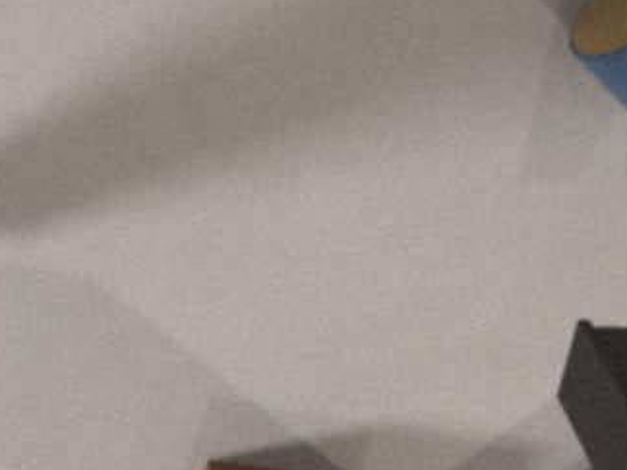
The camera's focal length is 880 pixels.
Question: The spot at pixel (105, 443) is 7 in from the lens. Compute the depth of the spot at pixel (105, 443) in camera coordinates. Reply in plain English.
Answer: It's 7 in away.

